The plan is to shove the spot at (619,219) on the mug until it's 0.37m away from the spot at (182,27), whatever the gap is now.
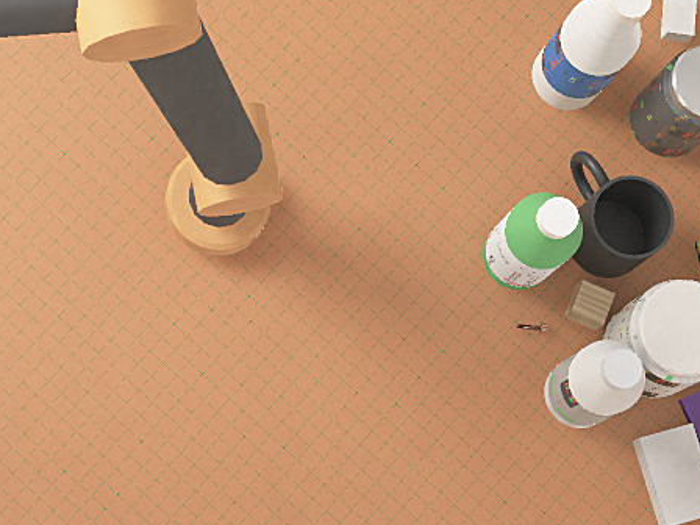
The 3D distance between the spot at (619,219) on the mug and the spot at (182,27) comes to 0.82m.
